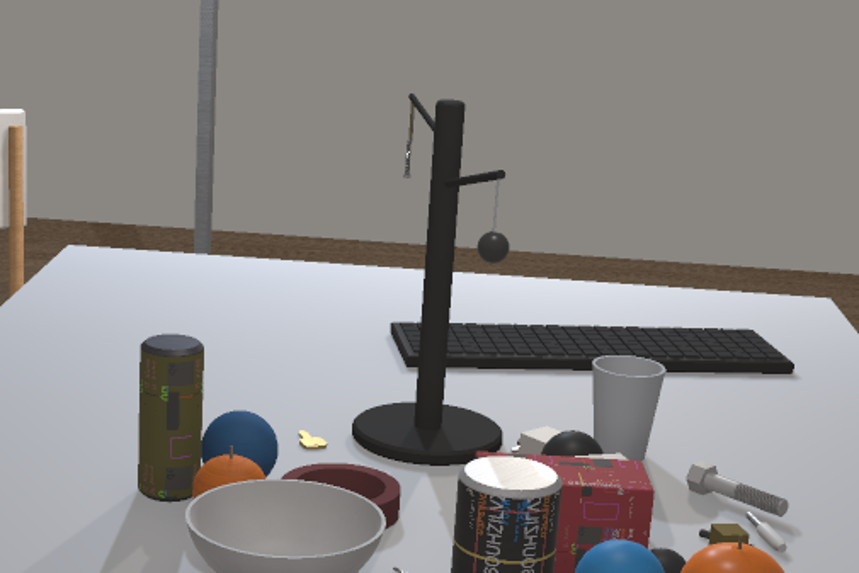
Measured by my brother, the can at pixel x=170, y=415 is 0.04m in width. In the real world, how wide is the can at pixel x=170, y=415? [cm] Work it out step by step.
Physical size = 4.0 cm, as given
There's nothing to calculate: the width is 4.0 cm.
